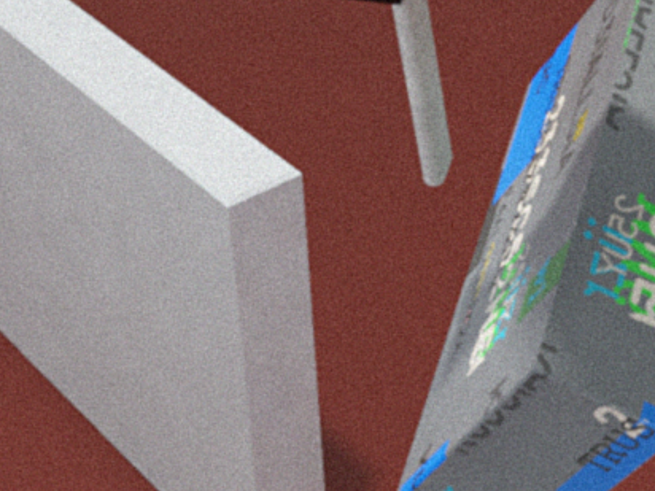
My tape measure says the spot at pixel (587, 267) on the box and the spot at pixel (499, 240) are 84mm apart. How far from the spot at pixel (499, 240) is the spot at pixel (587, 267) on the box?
84mm
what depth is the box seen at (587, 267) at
486mm
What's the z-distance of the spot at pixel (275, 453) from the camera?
1600mm
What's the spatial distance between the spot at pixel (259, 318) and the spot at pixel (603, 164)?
1016mm
